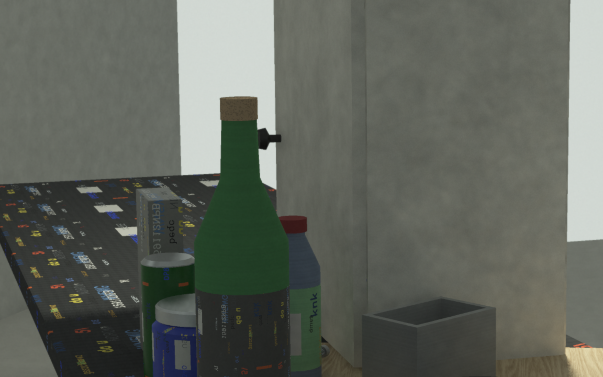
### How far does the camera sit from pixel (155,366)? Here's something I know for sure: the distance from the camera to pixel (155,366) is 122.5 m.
Roughly 122.5 cm. The 122.5 m figure must have the wrong number or unit.

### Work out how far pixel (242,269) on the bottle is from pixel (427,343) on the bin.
28.7 cm

